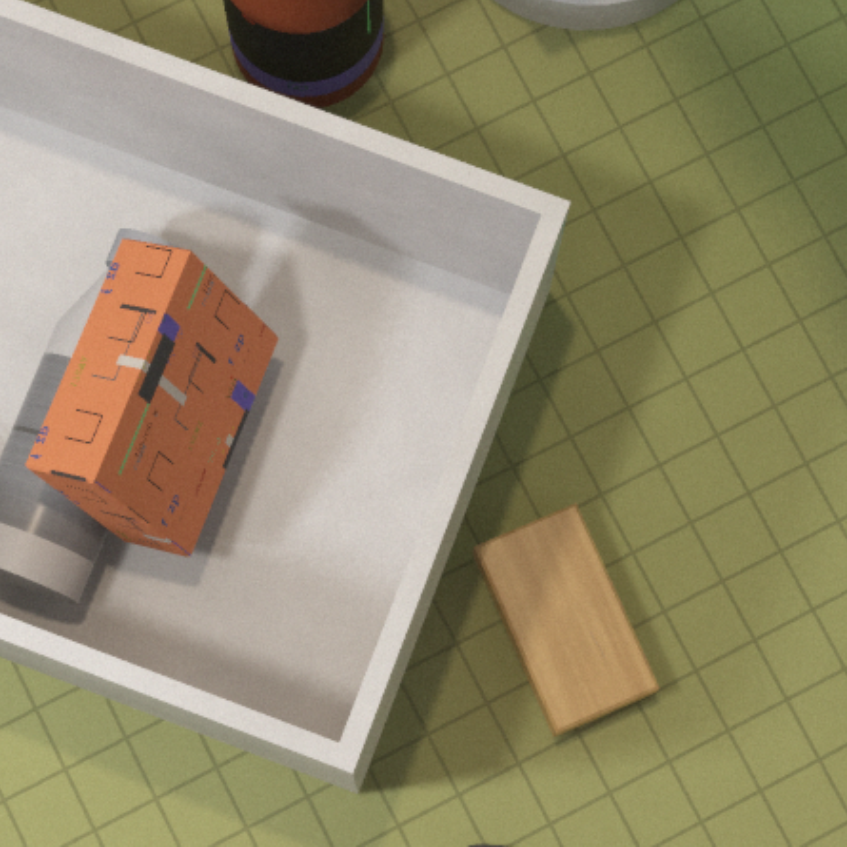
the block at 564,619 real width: 0.041 metres
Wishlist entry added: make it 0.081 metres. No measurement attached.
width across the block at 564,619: 0.041 metres
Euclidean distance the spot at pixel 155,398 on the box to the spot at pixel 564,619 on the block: 0.169 metres
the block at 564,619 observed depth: 0.922 metres
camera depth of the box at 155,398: 0.873 metres
